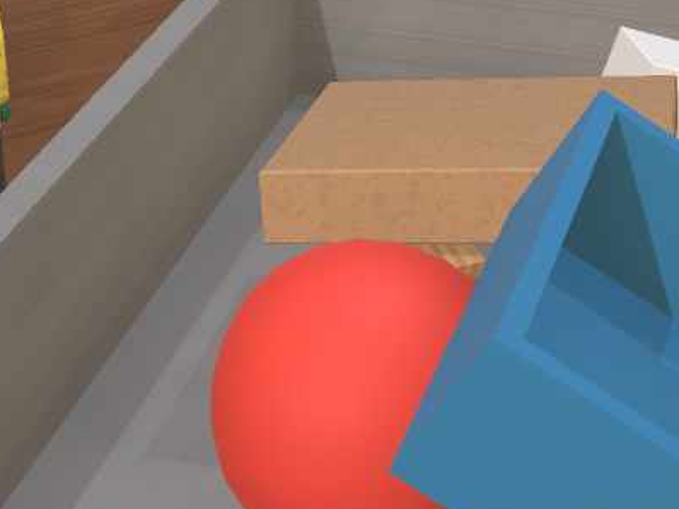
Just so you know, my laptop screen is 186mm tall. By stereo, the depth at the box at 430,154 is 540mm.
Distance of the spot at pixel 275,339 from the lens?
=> about 434mm
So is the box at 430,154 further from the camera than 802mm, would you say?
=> no
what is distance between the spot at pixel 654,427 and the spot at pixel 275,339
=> about 107mm
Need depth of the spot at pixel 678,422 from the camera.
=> about 448mm
